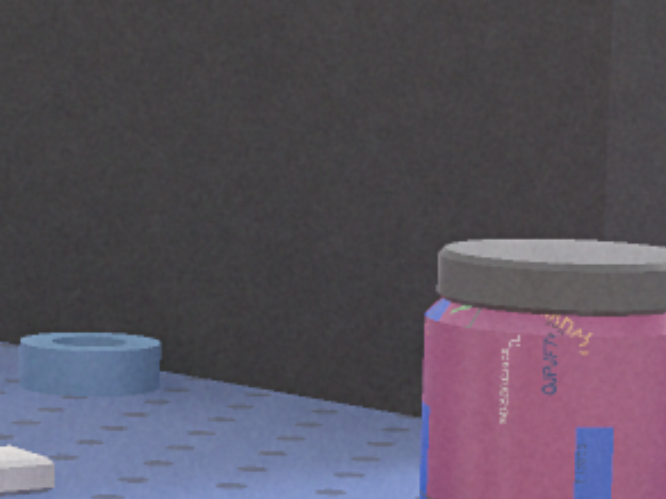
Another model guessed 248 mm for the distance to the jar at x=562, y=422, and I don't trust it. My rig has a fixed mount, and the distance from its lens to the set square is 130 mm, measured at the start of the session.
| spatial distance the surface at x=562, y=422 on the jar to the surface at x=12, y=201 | 575 mm. |
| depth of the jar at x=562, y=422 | 825 mm. |
